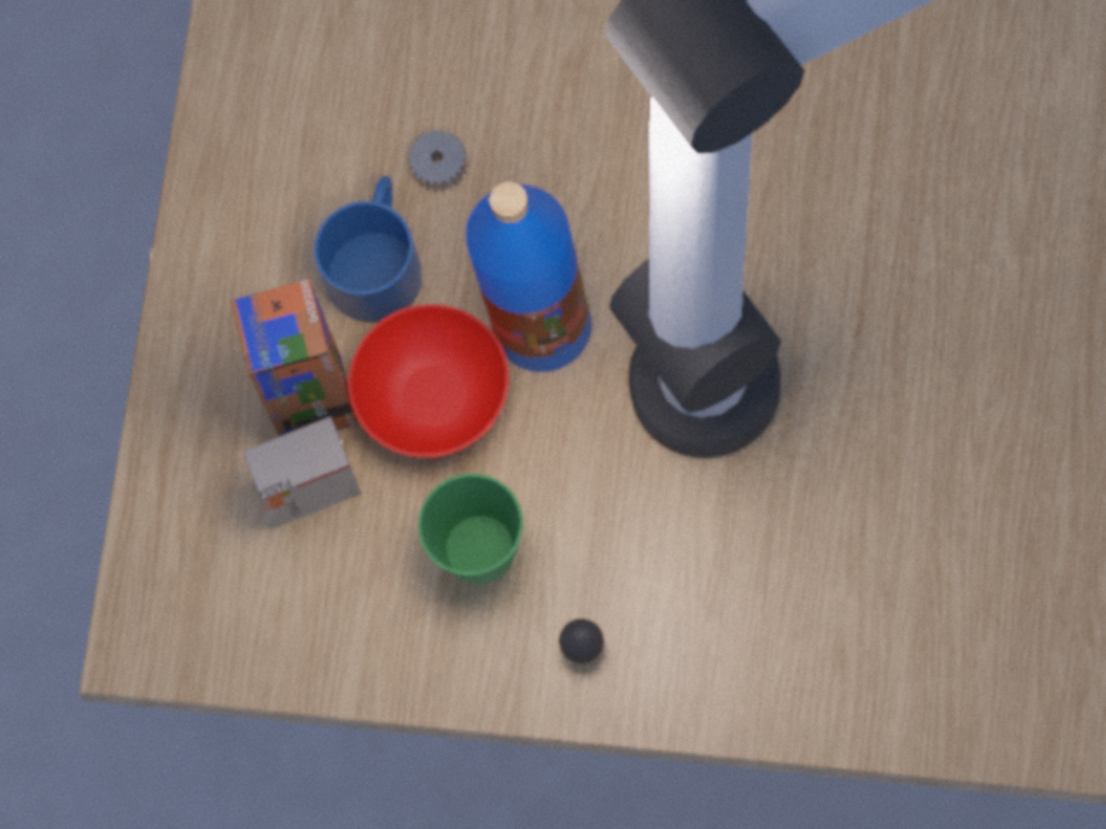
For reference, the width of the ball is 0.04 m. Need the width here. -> 0.04 m
